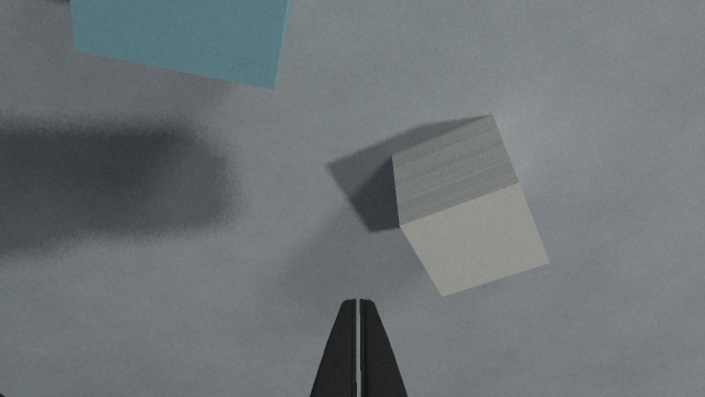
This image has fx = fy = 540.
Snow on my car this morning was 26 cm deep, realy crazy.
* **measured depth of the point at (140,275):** 24.4 cm
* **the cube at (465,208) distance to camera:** 16.9 cm
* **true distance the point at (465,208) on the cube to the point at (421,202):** 1.5 cm
